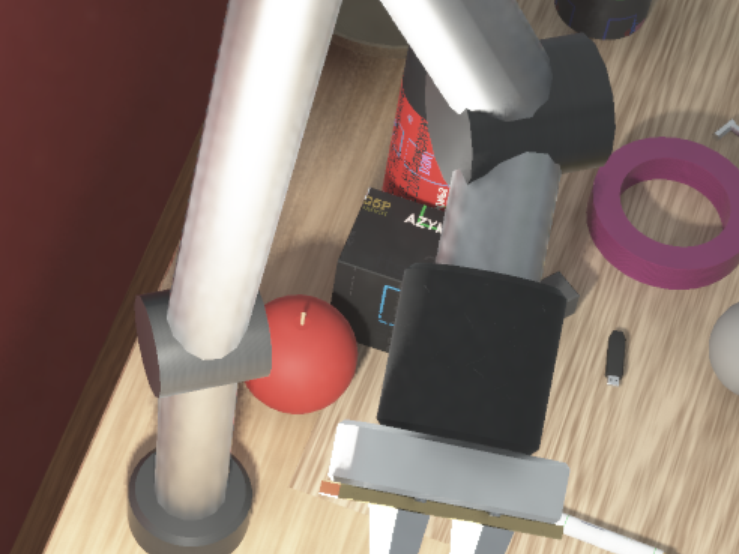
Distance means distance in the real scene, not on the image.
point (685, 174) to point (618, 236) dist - 8.8 centimeters
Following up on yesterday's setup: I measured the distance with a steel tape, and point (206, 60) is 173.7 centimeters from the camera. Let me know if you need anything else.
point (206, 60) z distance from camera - 173.7 centimeters
